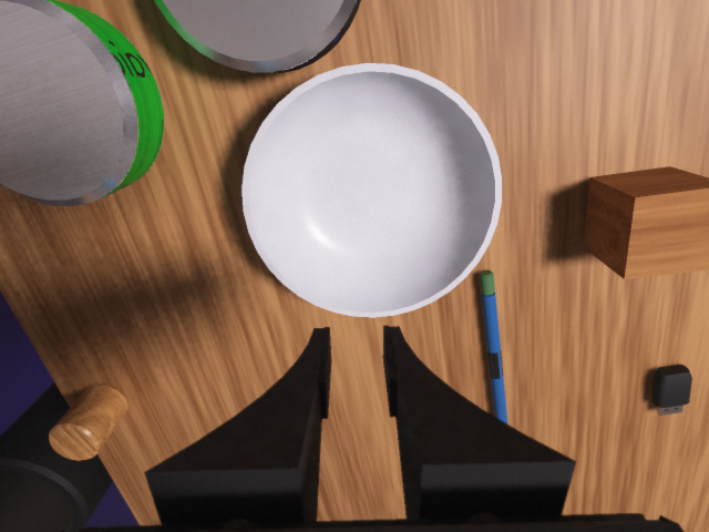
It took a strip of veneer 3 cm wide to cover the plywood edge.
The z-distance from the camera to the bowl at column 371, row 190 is 21.5 cm.
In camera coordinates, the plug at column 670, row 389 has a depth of 25.8 cm.
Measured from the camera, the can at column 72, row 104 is 17.2 cm away.
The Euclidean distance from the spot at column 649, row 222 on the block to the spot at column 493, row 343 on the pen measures 10.3 cm.
